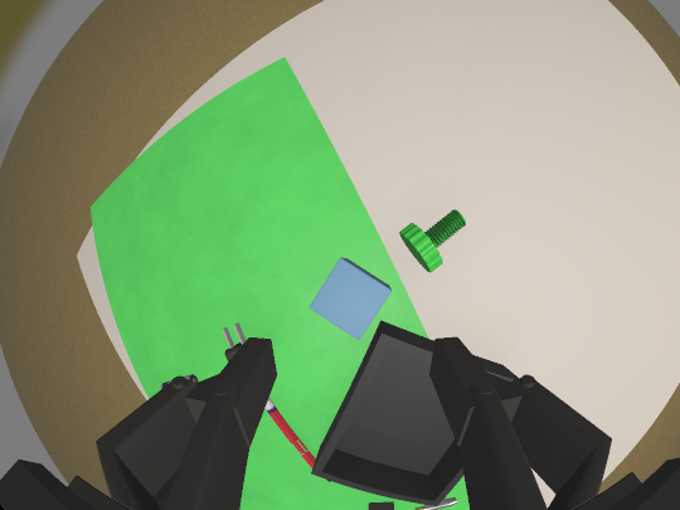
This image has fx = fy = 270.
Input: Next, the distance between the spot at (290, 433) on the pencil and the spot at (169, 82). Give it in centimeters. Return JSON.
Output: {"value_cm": 152.5}
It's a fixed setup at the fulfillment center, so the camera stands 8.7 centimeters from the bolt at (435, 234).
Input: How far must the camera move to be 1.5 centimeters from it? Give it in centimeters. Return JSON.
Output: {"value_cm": 7.2}
